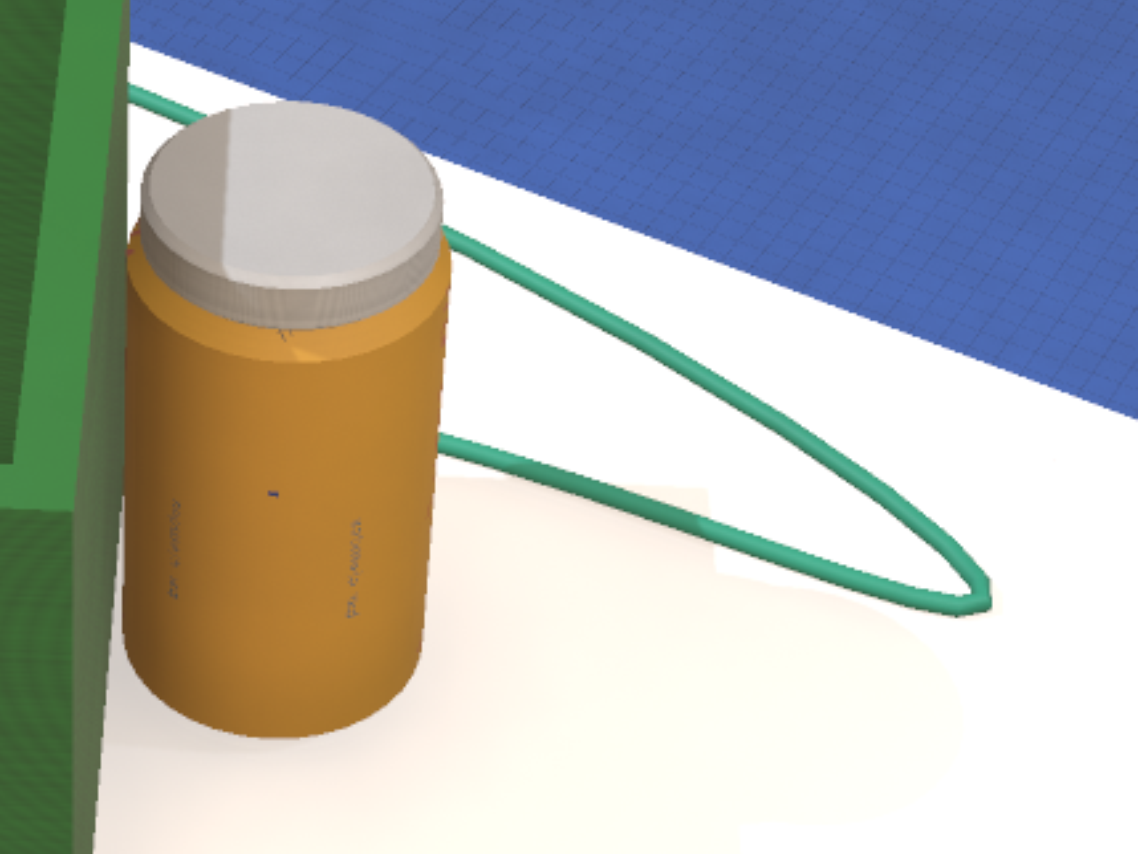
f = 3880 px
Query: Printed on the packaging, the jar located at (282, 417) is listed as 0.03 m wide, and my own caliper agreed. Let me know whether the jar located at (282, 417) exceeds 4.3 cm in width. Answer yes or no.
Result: no
